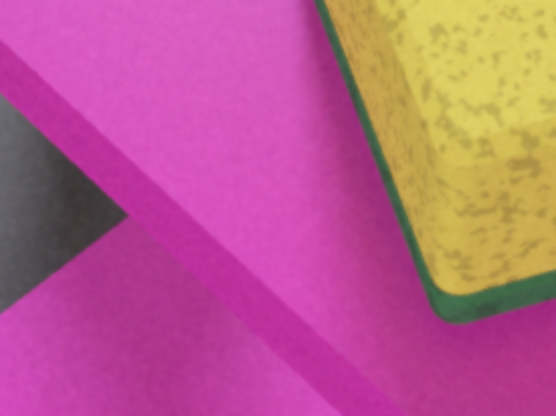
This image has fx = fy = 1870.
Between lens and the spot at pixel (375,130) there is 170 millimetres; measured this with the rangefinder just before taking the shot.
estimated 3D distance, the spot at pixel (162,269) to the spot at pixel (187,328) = 15 millimetres.
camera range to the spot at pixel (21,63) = 185 millimetres.
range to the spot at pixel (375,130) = 170 millimetres.
